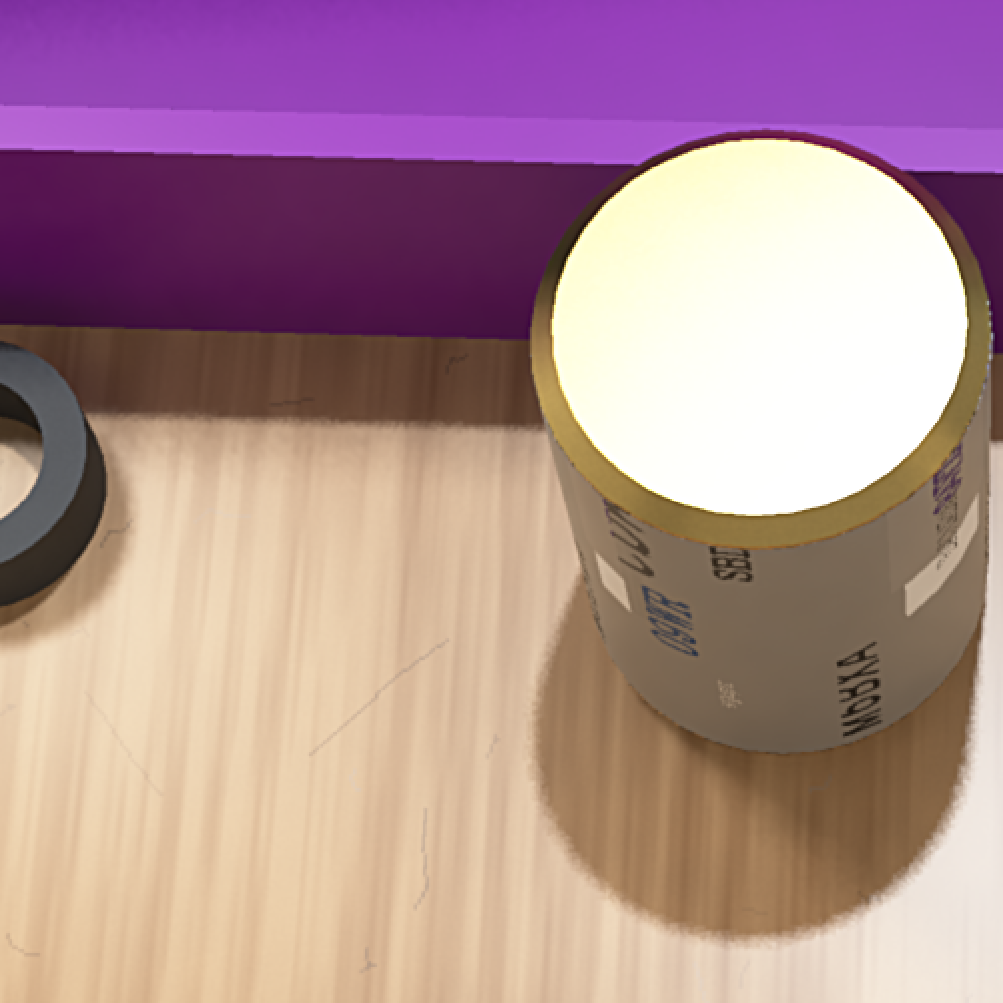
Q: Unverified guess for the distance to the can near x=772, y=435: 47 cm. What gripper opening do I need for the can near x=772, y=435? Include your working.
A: Depth: about 62.2 cm
Endpoints: (551, 442), (990, 442)
Size in pixels = 990 - 551 = 439 px
Focal length: about 3870 px
Physical size = depth * size in pixels / focal length = 62.2 * 439 / 3870 = 7.1 cm
